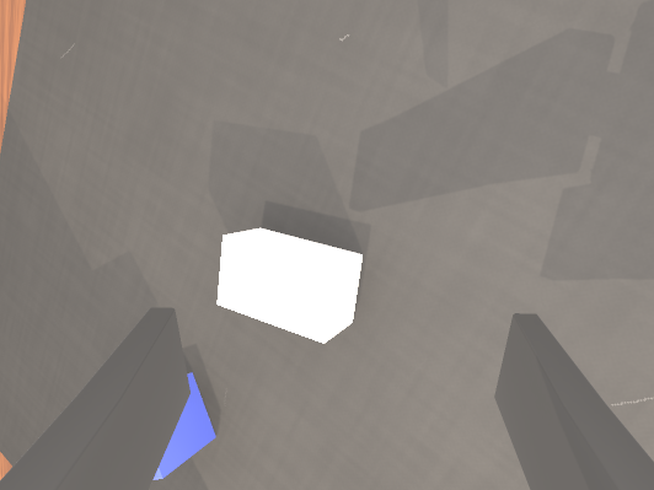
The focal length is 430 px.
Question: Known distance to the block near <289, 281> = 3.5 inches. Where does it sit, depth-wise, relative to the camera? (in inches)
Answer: 3.5 inches

